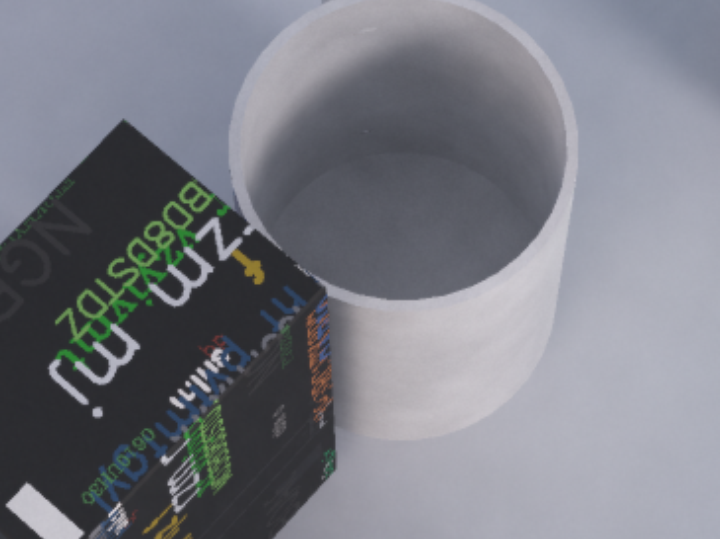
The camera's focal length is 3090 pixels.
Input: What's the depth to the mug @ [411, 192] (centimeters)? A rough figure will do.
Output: Approx. 90 cm.
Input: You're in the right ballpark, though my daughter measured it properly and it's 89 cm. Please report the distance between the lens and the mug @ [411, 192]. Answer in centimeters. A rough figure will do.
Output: 89 cm.
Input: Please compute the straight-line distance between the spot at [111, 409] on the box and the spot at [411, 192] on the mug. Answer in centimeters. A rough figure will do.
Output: Approx. 20 cm.
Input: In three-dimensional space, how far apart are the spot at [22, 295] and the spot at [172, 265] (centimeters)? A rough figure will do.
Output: Approx. 4 cm.
